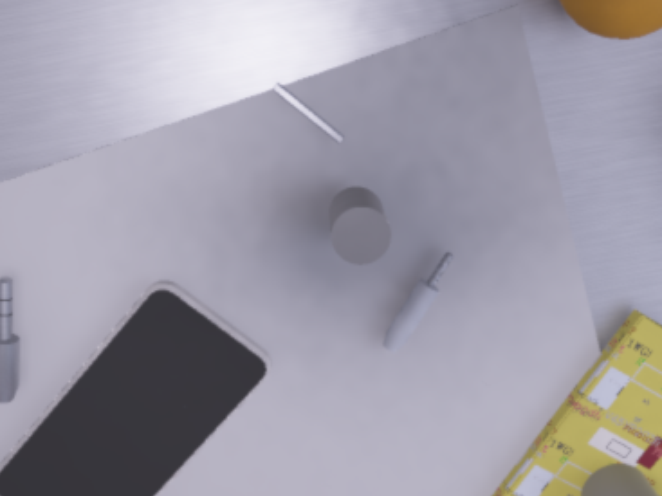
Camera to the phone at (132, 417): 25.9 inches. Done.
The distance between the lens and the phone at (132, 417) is 25.9 inches.
